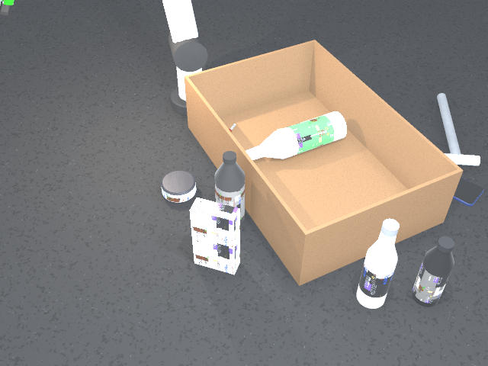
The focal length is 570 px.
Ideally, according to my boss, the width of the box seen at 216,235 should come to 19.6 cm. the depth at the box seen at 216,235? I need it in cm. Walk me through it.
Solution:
Actual span ≈ 10.1 cm
Endpoints: (192, 236), (239, 236)
Span in pixels = 239 - 192 = 47 px
Depth = focal length · actual span / span in pixels = 570 · 10.1 / 47 = 122.5 cm
